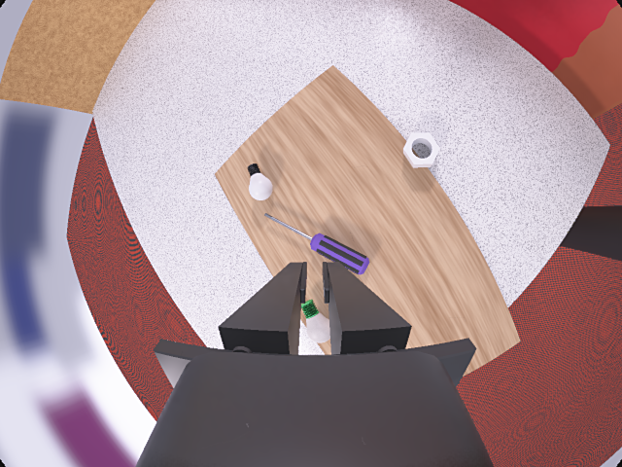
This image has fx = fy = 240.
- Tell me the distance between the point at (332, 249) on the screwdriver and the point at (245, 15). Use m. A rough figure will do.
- 0.43 meters
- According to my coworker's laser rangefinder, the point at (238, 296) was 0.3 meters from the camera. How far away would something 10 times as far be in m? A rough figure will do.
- 3 meters
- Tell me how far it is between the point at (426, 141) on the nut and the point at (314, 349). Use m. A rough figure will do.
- 0.26 meters
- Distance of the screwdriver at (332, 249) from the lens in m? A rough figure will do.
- 0.23 meters
